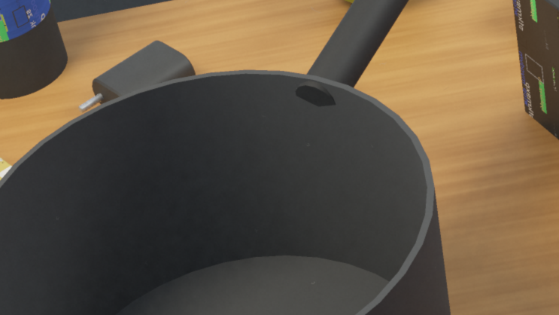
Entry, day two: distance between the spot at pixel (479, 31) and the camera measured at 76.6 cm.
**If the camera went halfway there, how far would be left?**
38.3 cm

